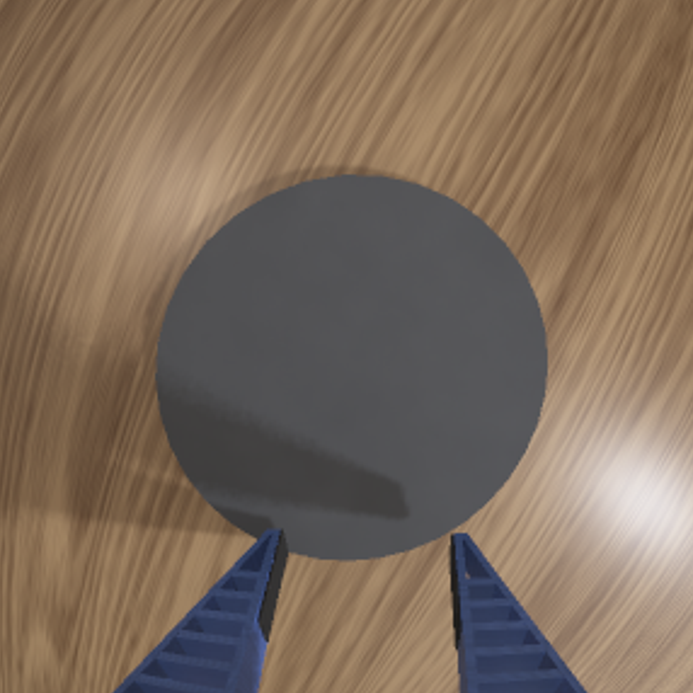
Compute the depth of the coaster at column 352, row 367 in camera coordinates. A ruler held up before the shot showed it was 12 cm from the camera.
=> 12 cm.
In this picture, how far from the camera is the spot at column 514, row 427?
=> 13 cm.
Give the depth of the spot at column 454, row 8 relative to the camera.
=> 11 cm.
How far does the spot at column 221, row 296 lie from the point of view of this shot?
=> 11 cm.
